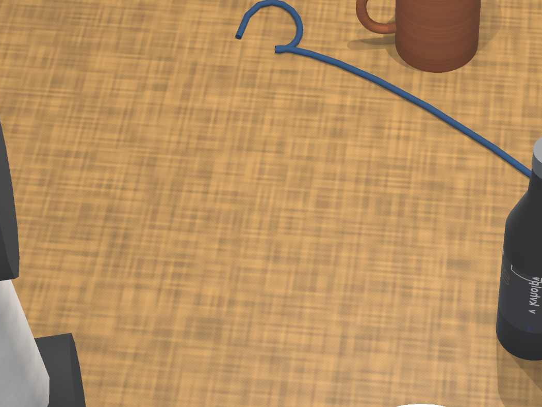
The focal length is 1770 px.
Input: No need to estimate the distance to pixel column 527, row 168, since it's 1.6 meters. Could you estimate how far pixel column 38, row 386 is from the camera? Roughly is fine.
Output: The range from the camera to pixel column 38, row 386 is 1.2 meters.
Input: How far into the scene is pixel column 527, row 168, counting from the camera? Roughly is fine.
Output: Along the camera's viewing axis, pixel column 527, row 168 is 1.6 meters out.
